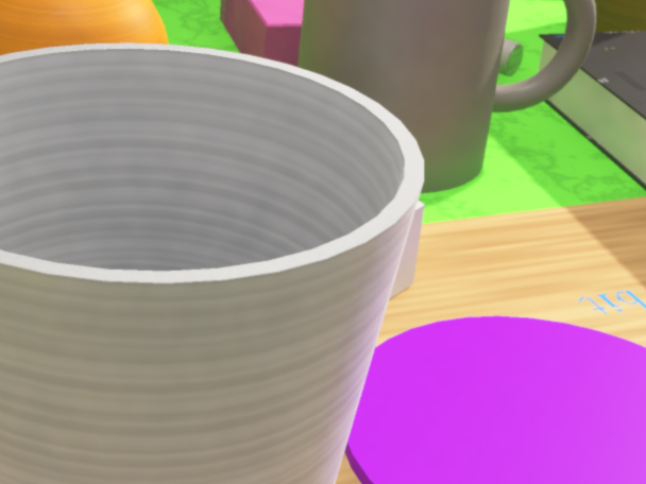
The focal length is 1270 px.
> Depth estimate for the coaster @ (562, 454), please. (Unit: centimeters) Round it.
31 cm
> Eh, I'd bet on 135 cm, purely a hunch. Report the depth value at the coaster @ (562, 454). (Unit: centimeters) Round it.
31 cm
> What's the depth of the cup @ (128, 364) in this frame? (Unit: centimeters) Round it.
17 cm
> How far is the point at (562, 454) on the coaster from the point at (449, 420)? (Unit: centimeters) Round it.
3 cm
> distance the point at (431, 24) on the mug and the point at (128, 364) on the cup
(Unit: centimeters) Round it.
26 cm
